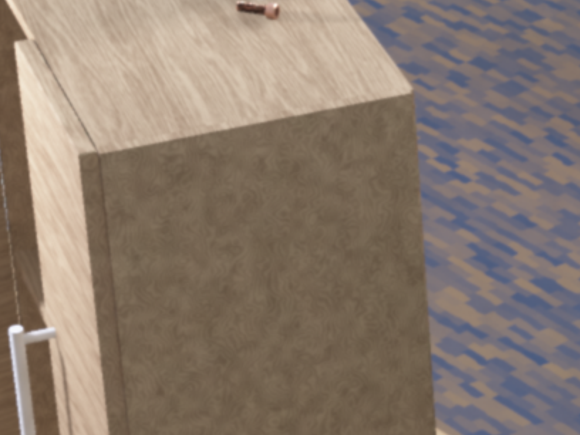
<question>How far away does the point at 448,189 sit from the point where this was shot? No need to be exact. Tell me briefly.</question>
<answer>The point at 448,189 is at a depth of 6.1 m.</answer>
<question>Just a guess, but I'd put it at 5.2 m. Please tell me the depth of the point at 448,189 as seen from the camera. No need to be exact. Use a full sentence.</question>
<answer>The range from the camera to the point at 448,189 is 6.1 m.</answer>
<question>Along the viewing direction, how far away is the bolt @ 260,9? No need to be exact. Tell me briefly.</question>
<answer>The depth at the bolt @ 260,9 is 3.2 m.</answer>
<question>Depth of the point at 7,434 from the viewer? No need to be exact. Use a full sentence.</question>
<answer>The camera is separated from the point at 7,434 by 3.6 m.</answer>
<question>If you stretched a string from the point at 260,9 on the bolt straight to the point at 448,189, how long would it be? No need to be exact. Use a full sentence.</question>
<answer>The straight-line distance between the point at 260,9 on the bolt and the point at 448,189 is 2.9 m.</answer>
